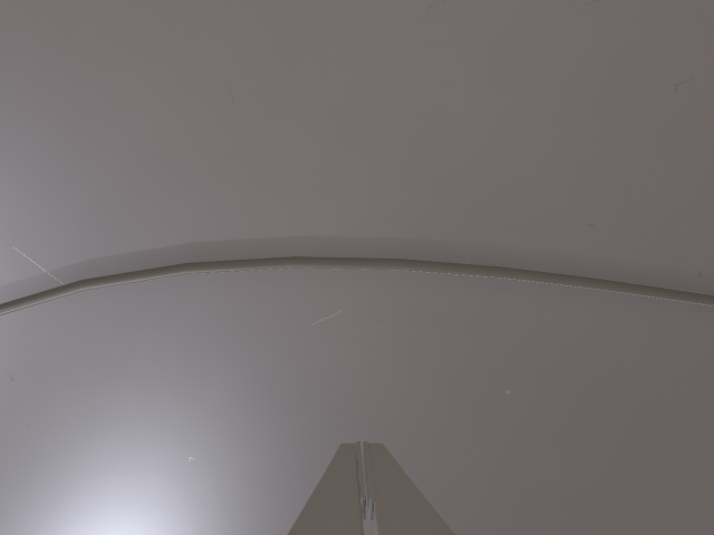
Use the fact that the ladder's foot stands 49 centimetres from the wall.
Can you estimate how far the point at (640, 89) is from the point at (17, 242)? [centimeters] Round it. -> 19 centimetres
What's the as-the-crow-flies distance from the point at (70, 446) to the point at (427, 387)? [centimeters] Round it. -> 13 centimetres
